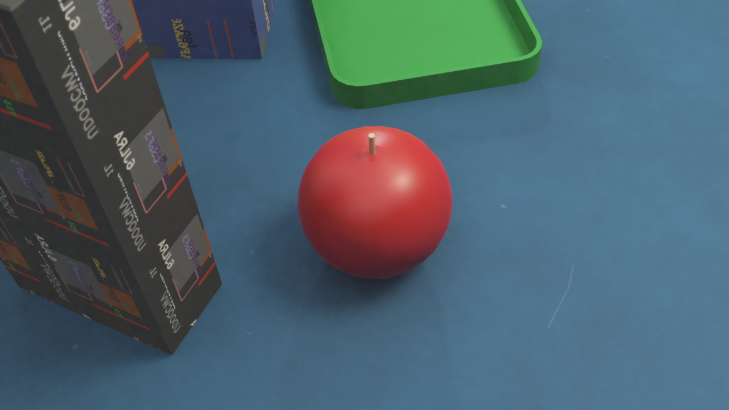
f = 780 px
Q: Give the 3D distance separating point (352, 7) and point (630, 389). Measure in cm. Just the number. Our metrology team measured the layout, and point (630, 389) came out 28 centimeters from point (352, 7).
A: 28
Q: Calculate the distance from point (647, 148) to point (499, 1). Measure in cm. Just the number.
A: 13.8
